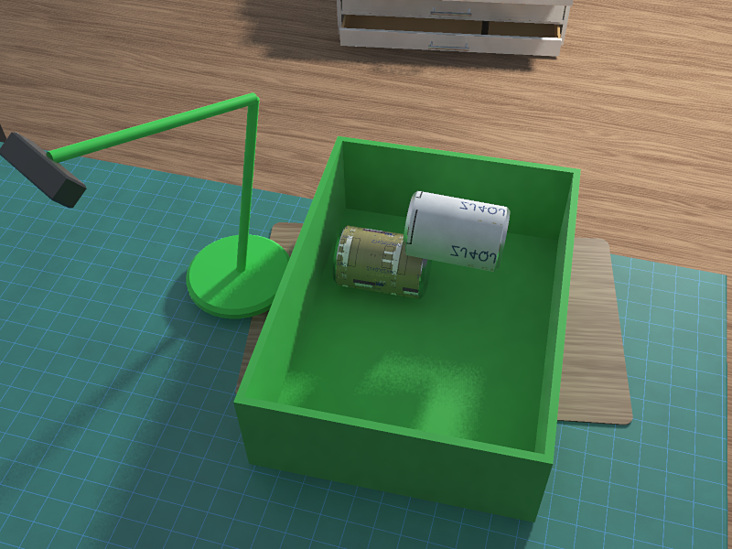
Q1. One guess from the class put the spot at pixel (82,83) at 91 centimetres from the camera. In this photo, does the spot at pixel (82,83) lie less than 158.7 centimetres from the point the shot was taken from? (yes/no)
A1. no

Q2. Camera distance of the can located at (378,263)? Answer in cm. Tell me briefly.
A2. Estimated at 98 centimetres.

